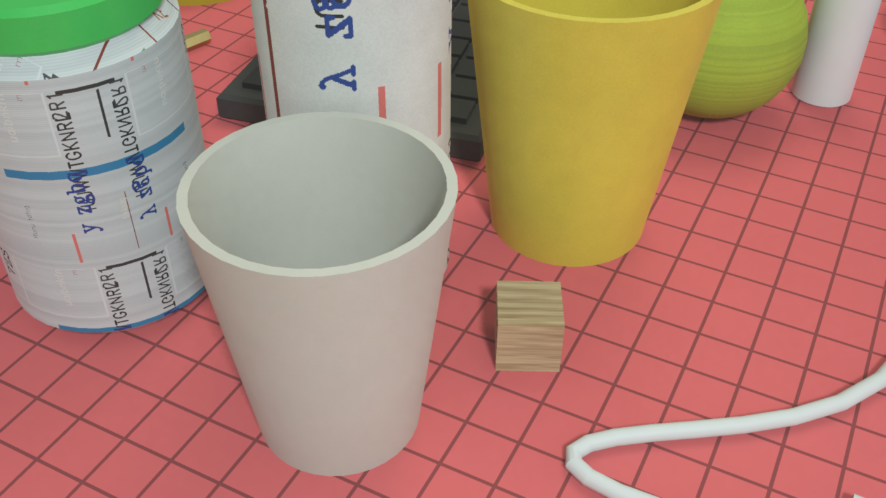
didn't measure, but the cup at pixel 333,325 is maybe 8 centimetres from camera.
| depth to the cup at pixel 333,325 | 25 centimetres. |
